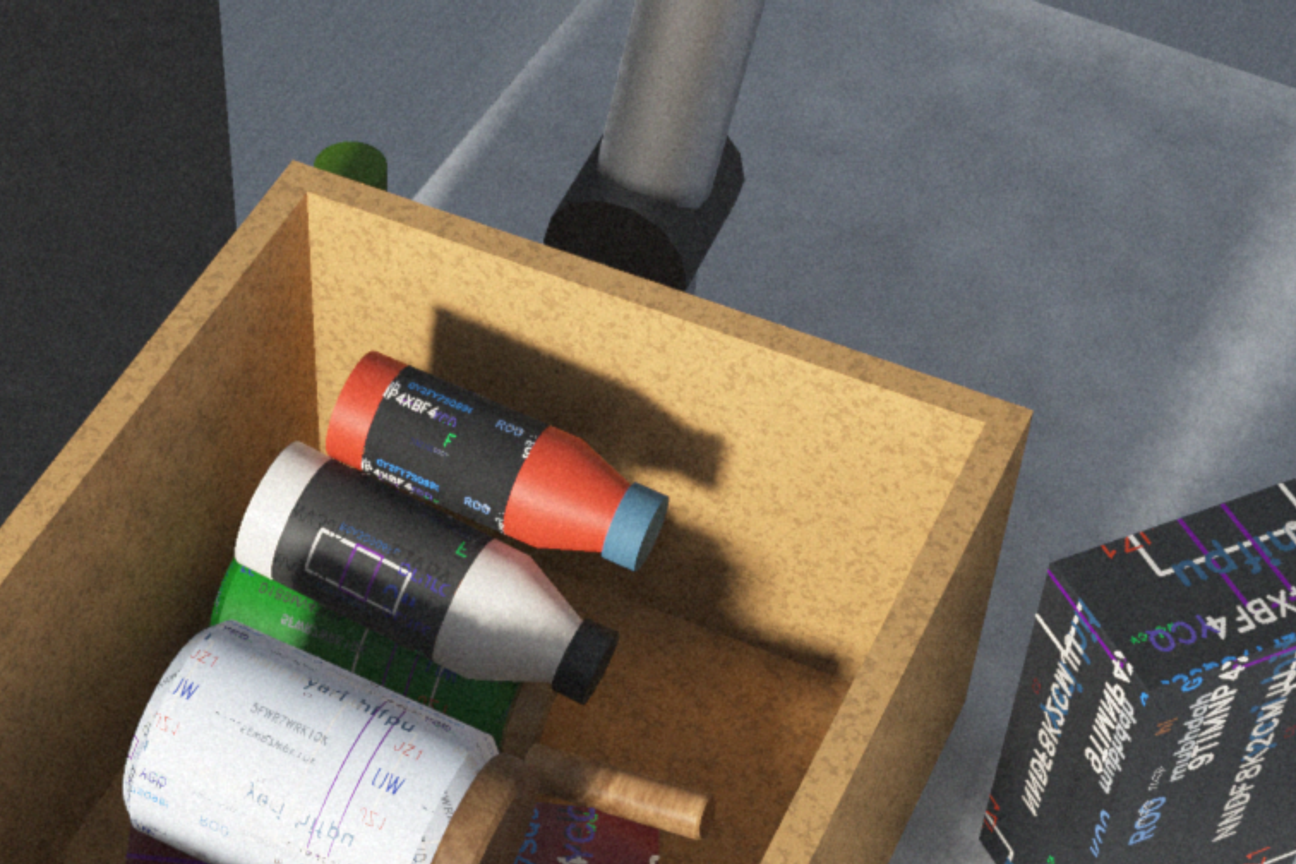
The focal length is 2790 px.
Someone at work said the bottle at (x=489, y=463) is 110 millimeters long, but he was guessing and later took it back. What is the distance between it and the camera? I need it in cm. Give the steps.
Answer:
Real size ~ 12.7 cm
Edge pixels: (337, 398), (657, 535)
Apparent size = sqrt((657 - 337)**2 + (535 - 398)**2) = 348 px
Distance = focal length * real size / apparent size = 2790 * 12.7 / 348 = 101.8 cm
